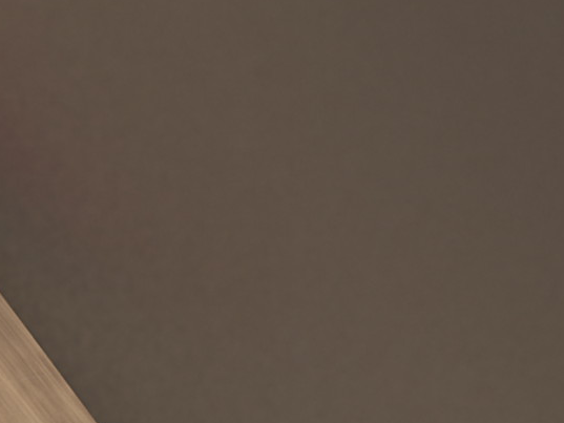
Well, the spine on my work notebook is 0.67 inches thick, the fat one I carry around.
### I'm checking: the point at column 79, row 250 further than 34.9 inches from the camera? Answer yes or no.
no

